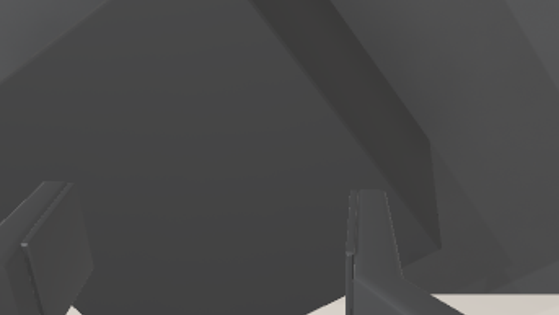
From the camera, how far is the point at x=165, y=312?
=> about 264mm
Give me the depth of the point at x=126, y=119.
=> about 221mm
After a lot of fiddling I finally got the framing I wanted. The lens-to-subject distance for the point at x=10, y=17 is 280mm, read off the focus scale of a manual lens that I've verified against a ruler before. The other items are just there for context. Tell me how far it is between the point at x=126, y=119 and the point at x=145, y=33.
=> about 30mm
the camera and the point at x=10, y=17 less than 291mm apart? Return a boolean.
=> true
